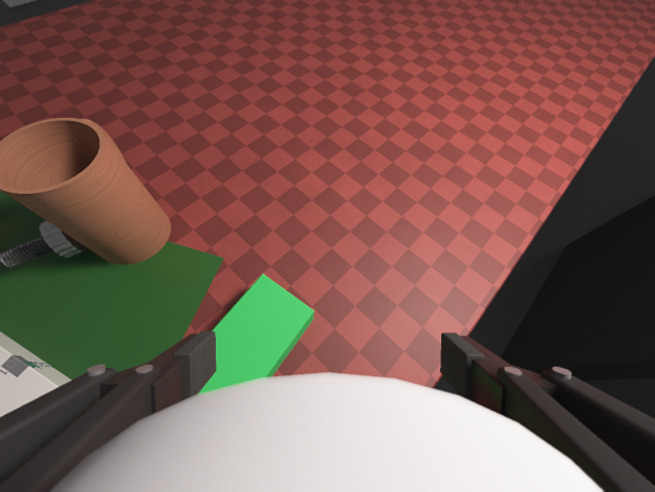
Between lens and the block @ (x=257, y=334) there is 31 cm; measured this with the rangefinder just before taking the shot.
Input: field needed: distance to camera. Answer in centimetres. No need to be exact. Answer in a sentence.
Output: The distance between the lens and the block @ (x=257, y=334) is 31 cm.
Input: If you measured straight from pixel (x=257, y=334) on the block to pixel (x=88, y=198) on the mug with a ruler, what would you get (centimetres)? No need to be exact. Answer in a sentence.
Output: Measured in 3D, the distance from pixel (x=257, y=334) on the block to pixel (x=88, y=198) on the mug is 22 cm.
